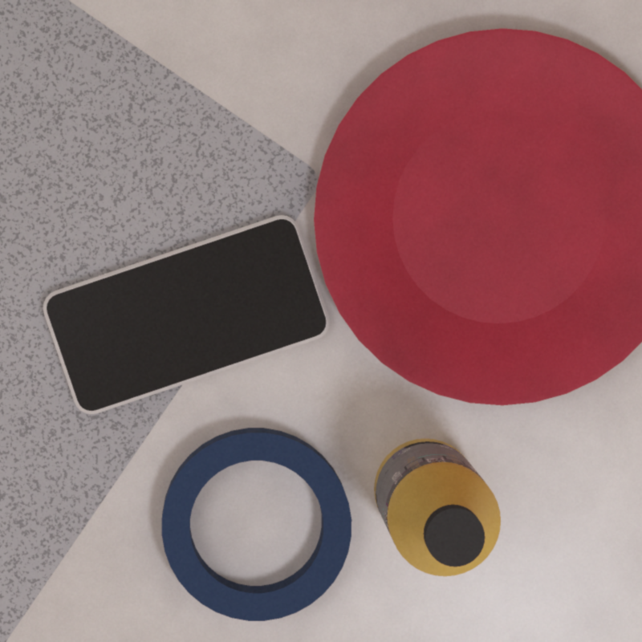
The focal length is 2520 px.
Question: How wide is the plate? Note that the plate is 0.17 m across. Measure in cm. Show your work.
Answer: Physical size = 17.0 cm (from the question)
There's nothing to calculate: the width is 17.0 cm.
